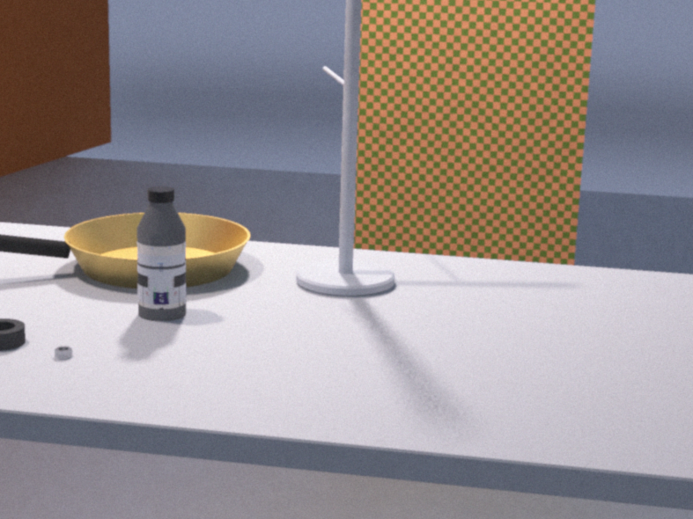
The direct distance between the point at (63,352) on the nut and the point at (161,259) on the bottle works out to 0.17 m.
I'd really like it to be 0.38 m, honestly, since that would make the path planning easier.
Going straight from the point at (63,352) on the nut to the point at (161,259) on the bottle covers 0.17 m.
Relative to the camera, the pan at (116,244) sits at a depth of 1.74 m.
